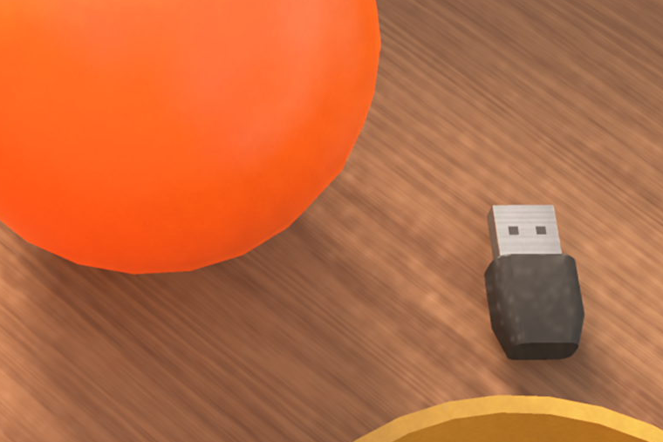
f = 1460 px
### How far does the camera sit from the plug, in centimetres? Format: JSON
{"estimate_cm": 26.9}

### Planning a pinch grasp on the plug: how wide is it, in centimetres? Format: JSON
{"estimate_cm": 1.7}

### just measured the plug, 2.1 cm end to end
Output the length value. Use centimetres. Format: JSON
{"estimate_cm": 2.1}

